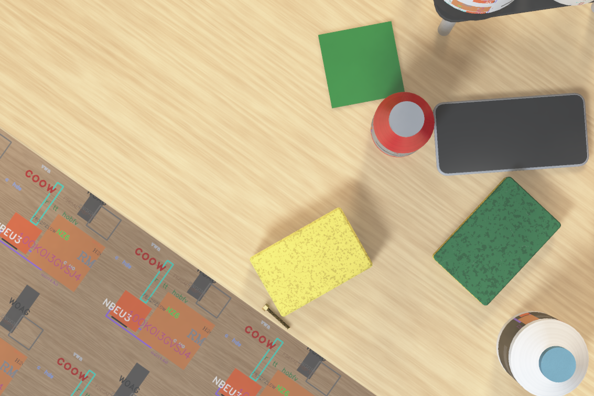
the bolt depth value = 126cm.
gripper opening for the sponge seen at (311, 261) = 6cm.
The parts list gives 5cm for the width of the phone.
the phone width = 5cm.
